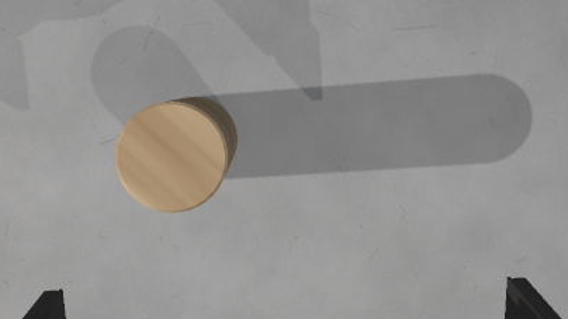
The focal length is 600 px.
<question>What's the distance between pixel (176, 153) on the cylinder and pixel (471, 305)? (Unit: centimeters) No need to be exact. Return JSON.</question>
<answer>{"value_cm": 15}</answer>
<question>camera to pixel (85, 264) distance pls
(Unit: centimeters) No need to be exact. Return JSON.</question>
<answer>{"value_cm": 25}</answer>
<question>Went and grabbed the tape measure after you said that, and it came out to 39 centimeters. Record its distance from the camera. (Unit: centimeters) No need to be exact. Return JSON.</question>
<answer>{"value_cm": 39}</answer>
